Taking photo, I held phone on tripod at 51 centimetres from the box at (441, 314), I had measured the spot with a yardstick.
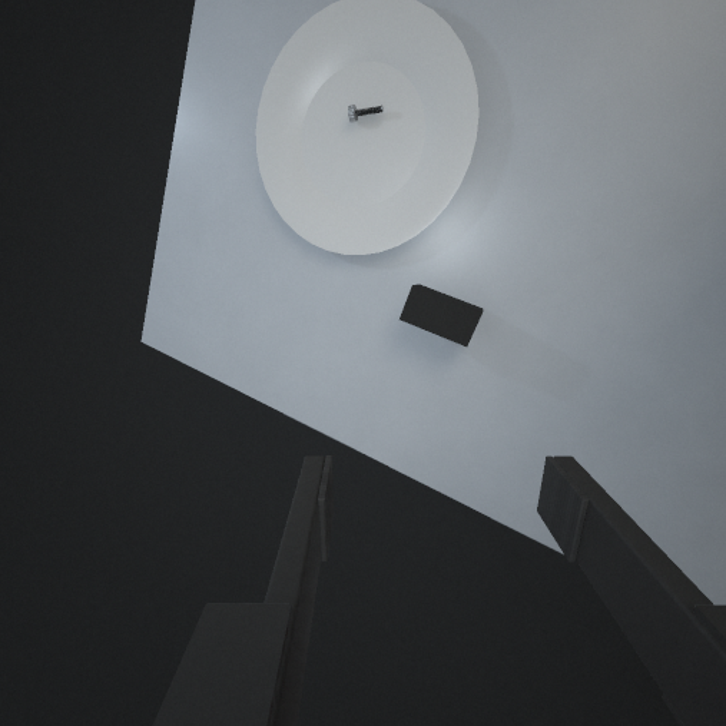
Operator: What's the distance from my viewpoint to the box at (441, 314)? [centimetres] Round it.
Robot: 51
